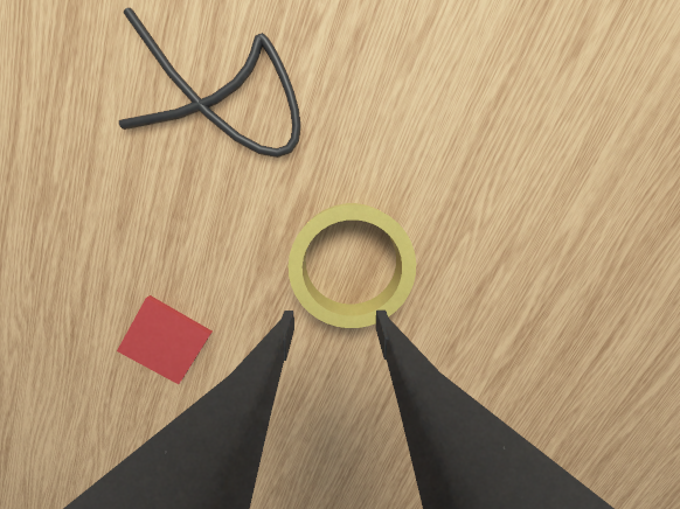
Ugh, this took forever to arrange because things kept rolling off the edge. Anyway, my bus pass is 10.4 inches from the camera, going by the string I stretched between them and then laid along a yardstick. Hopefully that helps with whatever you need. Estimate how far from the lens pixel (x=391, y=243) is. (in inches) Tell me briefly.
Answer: Measured from the camera, pixel (x=391, y=243) is 9.5 inches away.
